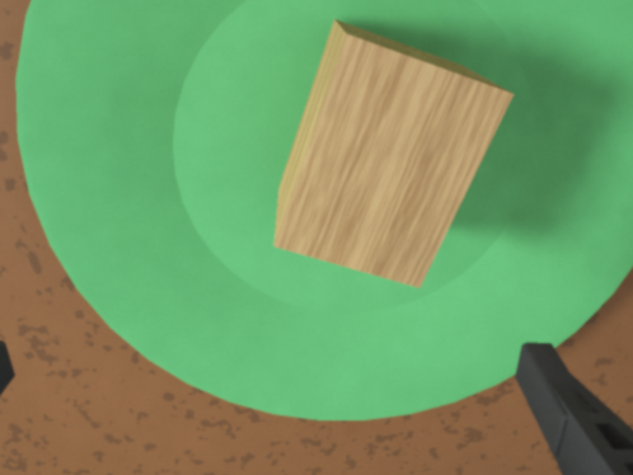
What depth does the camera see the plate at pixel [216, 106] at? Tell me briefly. It's about 21.7 centimetres away.
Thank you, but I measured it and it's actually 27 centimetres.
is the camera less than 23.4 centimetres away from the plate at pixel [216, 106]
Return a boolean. False
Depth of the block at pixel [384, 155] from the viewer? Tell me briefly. Depth: 21.1 centimetres.
